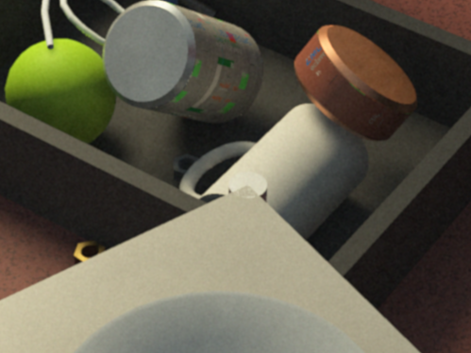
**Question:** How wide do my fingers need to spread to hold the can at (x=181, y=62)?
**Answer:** about 71 millimeters

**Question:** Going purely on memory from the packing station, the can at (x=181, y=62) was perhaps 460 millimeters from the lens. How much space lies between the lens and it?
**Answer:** about 1062 millimeters

